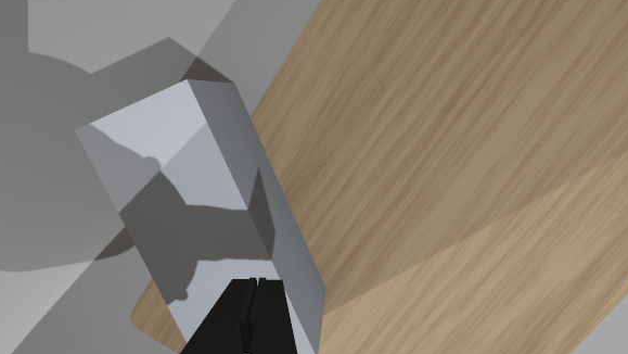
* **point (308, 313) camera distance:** 184 millimeters
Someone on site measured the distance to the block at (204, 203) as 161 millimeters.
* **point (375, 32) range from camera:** 200 millimeters
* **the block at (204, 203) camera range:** 161 millimeters
